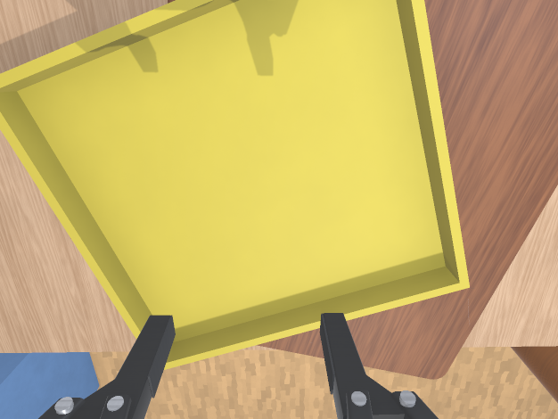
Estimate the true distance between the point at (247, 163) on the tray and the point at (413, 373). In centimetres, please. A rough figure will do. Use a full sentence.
From the point at (247, 163) on the tray to the point at (413, 373) it is 28 centimeters.
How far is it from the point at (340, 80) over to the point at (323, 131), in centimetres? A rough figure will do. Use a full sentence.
Taking depth into account, the point at (340, 80) and the point at (323, 131) are 4 centimeters apart.
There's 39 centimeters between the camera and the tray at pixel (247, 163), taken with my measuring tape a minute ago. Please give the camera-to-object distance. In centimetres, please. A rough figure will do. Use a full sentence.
Relative to the camera, the tray at pixel (247, 163) sits at a depth of 39 centimeters.
